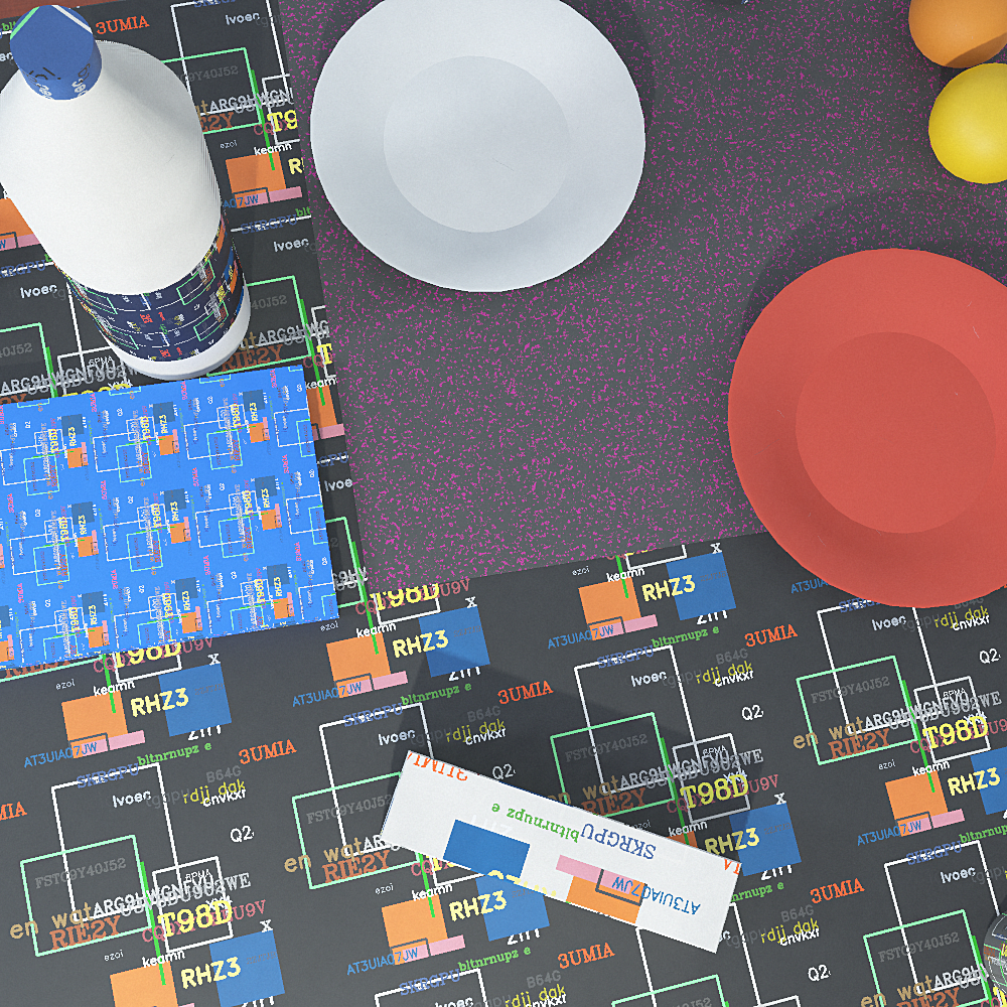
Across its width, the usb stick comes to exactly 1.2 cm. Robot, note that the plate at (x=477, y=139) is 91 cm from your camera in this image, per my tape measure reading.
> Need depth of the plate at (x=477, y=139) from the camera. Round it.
91 cm
